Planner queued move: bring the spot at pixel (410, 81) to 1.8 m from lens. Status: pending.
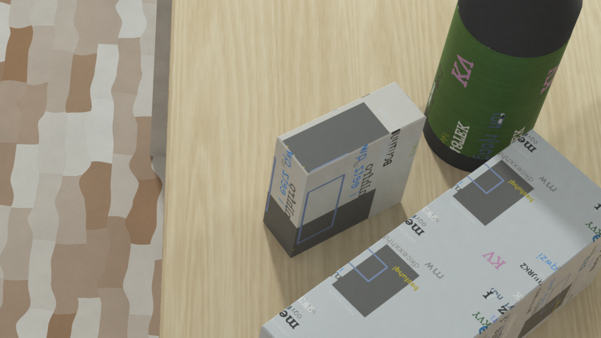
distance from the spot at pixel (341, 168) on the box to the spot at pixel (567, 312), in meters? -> 0.165
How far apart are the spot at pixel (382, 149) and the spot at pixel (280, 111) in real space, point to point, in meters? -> 0.119
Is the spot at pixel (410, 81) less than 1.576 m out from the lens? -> yes
